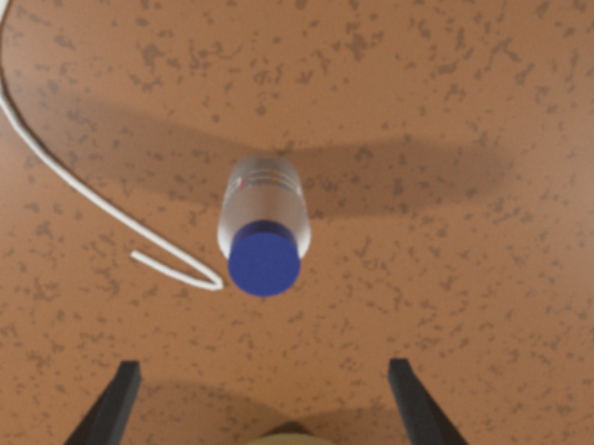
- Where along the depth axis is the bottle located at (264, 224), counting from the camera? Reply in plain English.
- Maybe 19.4 centimeters.
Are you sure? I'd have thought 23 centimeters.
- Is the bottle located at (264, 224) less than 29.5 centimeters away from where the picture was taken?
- yep
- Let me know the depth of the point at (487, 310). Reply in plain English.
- Estimated at 32.6 centimeters.
